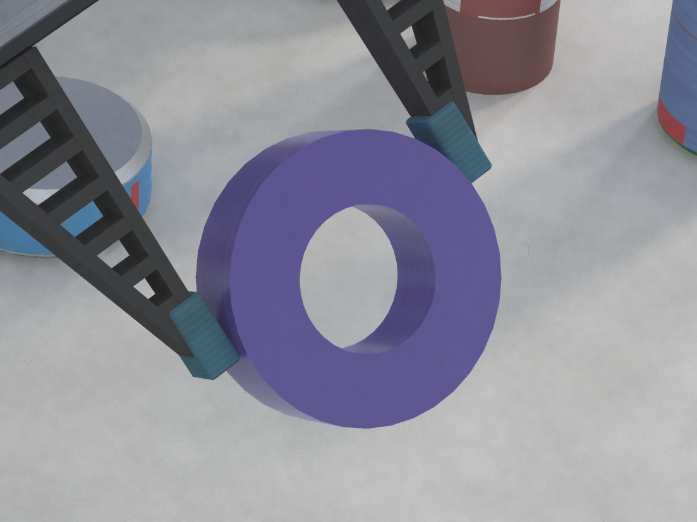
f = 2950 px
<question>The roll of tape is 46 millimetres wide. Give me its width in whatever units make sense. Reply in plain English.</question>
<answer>46 millimetres wide.</answer>
